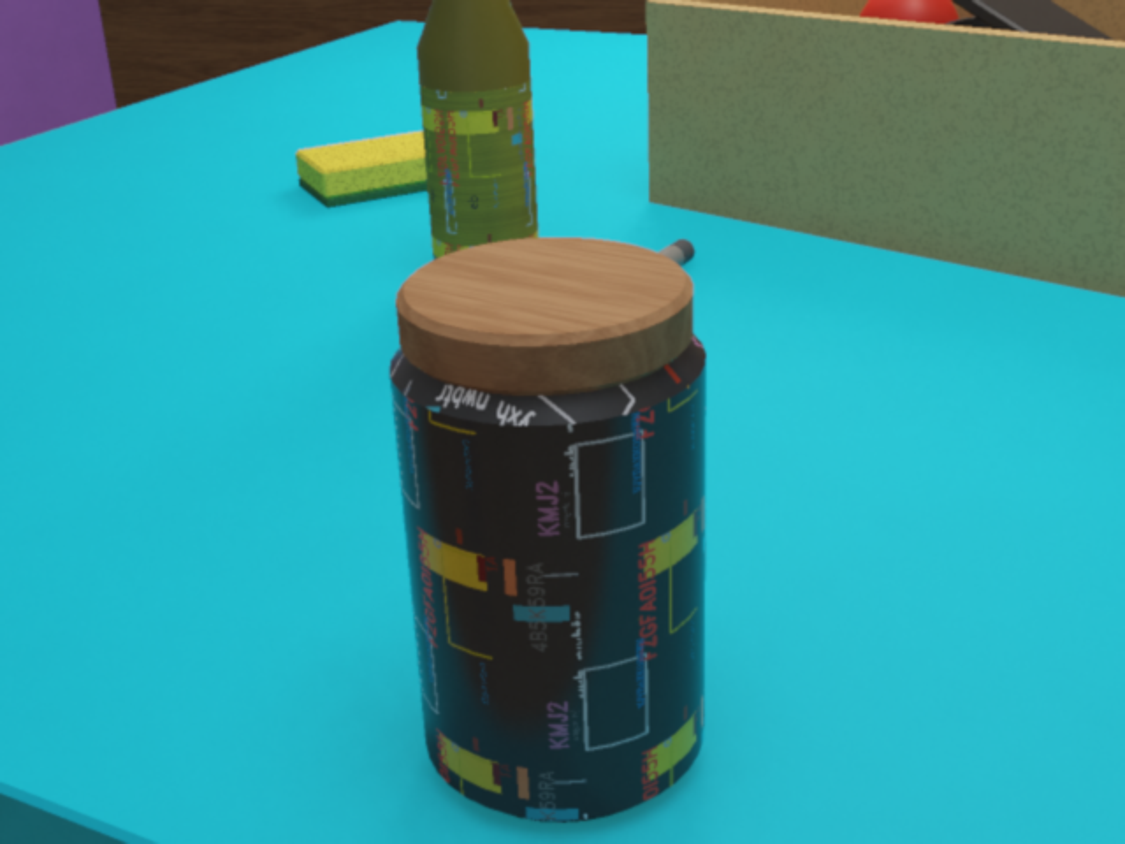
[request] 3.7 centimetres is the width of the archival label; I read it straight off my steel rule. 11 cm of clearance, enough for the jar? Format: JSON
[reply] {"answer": true}
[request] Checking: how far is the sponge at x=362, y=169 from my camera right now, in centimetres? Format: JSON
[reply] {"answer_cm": 89.4}
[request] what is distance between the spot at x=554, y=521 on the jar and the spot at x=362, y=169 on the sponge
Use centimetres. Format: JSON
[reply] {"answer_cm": 60.2}
